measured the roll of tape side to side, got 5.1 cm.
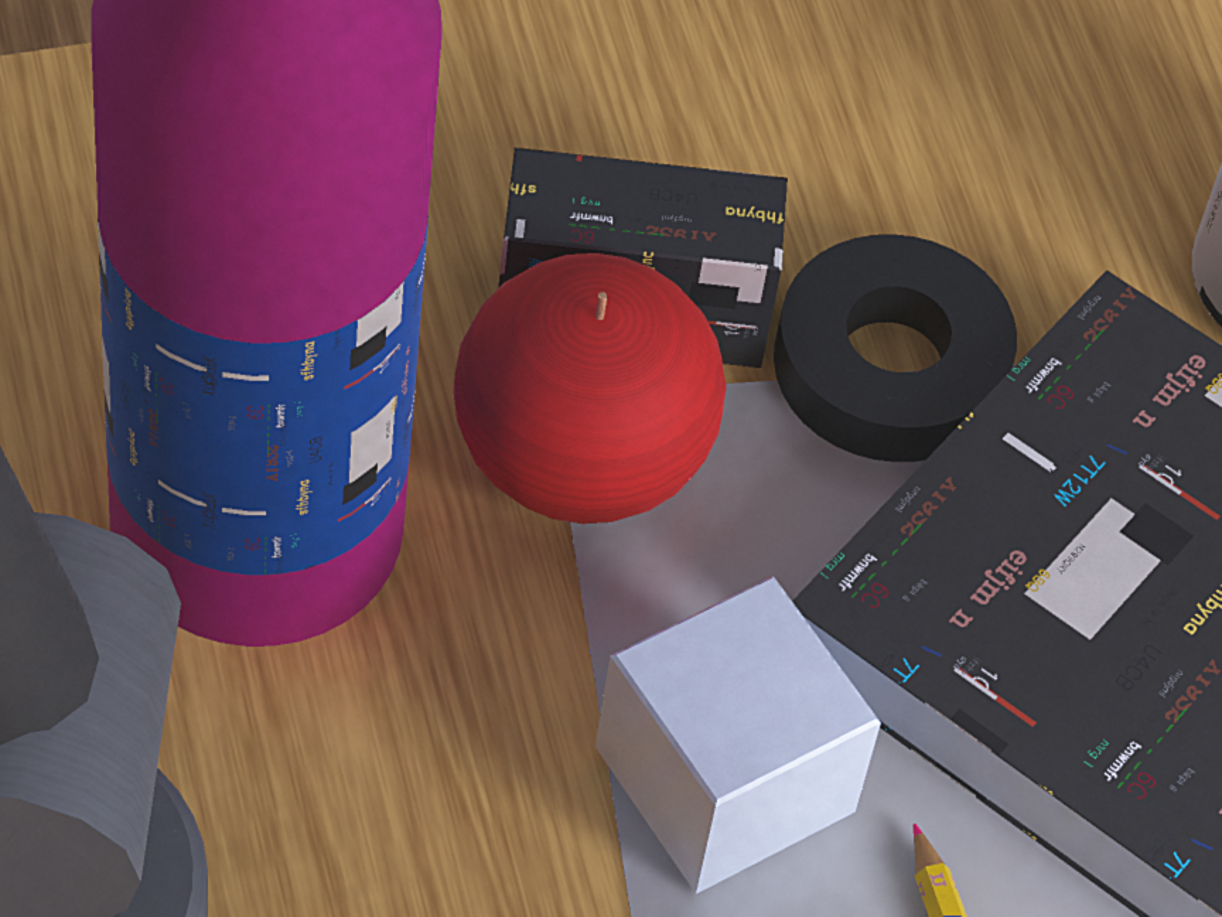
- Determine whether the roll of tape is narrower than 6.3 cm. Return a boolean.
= true
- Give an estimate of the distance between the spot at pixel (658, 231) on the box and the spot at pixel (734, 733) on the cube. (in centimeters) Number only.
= 12.5
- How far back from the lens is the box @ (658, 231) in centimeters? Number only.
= 85.3
